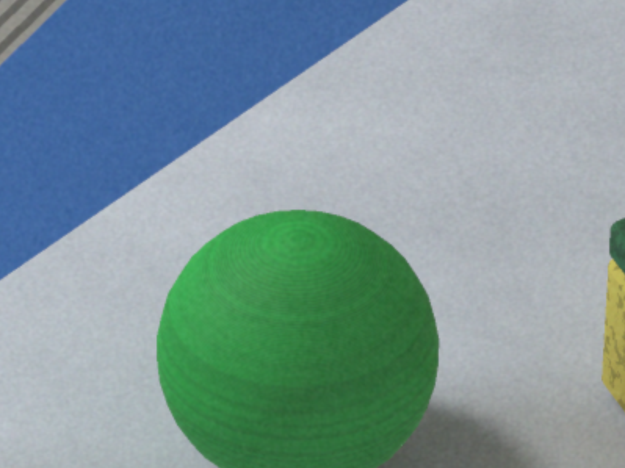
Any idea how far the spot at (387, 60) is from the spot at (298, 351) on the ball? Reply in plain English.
5 inches
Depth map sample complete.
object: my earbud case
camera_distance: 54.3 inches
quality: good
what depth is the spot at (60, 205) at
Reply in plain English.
About 44.2 inches.
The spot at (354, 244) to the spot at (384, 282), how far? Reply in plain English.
I get 0.3 inches.
